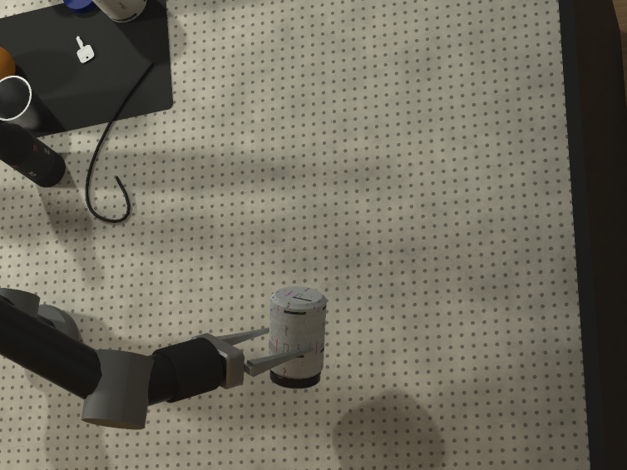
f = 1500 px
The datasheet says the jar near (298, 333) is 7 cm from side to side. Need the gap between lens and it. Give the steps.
Real size = 7.0 cm (from the question)
Edges: (269, 336), (323, 338)
Apparent size = √((323 − 269)² + (338 − 336)²) = 54 px
Distance = focal length × real size ÷ apparent size = 1500 × 7.0 ÷ 54 = 194.4 cm
